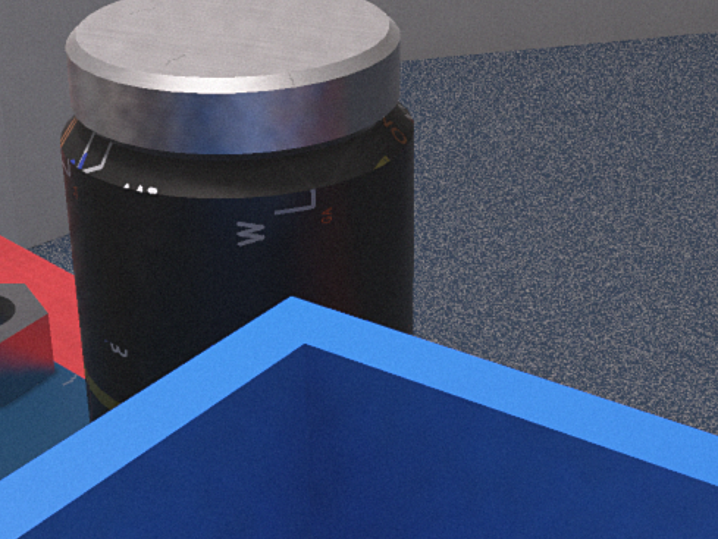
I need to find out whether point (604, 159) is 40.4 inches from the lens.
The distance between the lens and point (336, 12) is 11.2 inches.
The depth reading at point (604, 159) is 115.7 inches.
